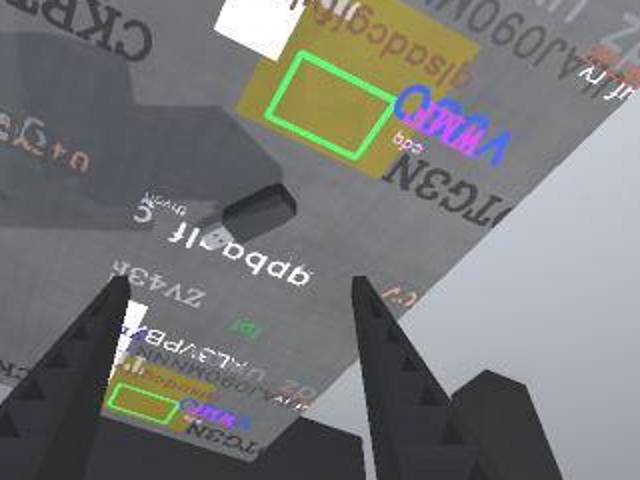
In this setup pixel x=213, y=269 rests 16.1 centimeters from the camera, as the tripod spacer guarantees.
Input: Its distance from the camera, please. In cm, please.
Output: 16.1 centimeters
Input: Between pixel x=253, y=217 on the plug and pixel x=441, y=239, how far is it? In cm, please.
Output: about 5.7 centimeters
